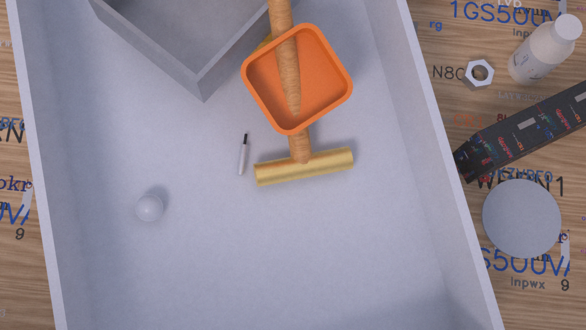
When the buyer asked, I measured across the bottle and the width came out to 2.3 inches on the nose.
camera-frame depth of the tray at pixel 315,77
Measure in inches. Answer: 36.1 inches from the camera.
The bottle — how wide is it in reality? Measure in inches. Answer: 2.3 inches, as you mentioned.
